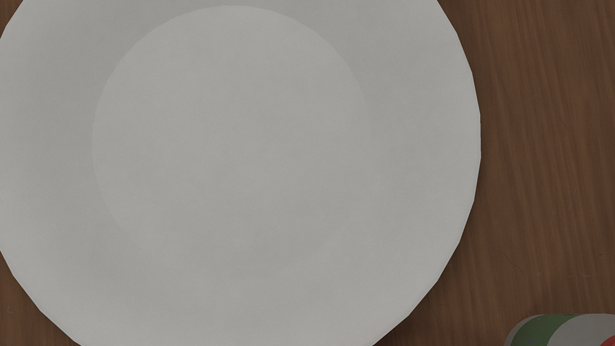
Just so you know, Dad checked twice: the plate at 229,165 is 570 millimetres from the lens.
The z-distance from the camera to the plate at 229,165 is 570 millimetres.
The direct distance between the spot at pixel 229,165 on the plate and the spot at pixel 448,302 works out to 154 millimetres.
